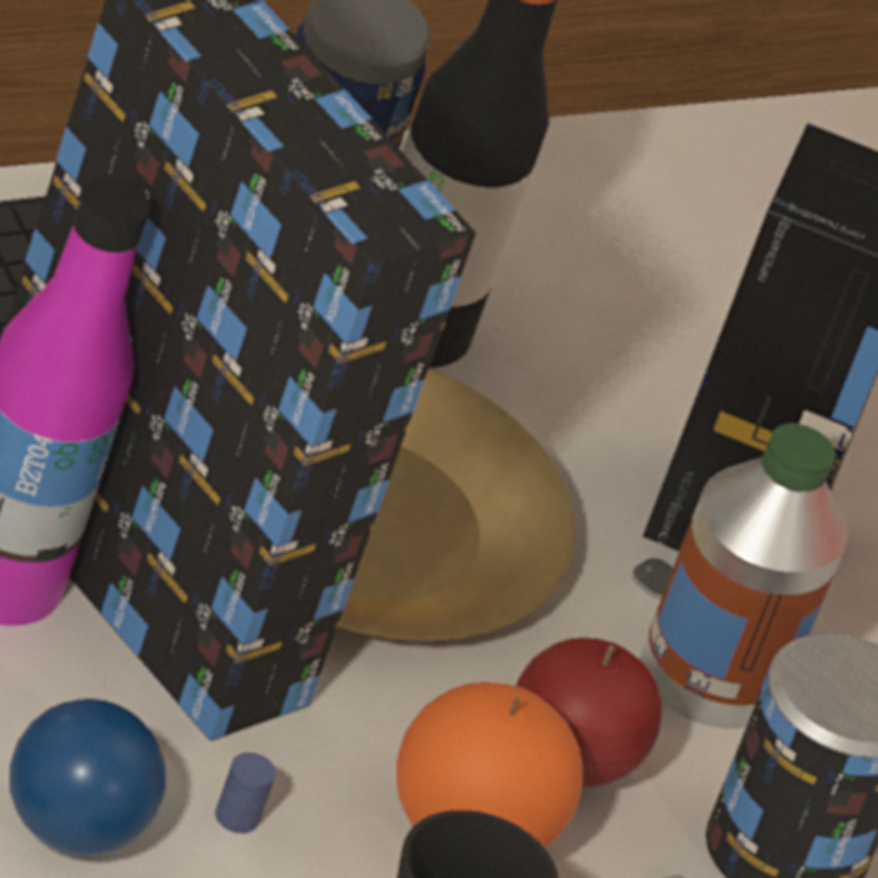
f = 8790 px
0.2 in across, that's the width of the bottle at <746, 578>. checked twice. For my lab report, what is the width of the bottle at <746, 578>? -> That 0.2 in doesn't fit this picture. I'd estimate 0.2 feet.
